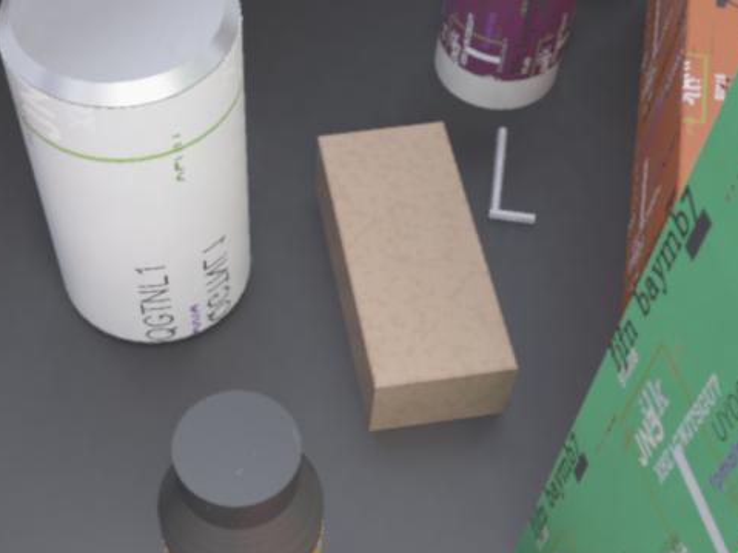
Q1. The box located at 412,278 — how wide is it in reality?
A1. 4.9 centimetres.

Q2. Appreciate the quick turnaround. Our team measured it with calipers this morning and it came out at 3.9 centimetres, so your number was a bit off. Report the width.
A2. 3.9 centimetres.

